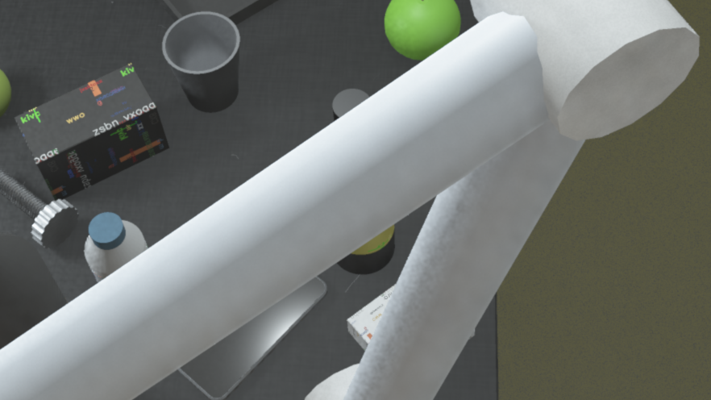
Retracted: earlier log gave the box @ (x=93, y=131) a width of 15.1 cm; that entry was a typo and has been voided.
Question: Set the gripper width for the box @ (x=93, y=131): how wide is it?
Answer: 12.5 cm

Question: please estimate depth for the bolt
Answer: 108.8 cm

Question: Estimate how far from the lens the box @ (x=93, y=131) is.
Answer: 110.2 cm

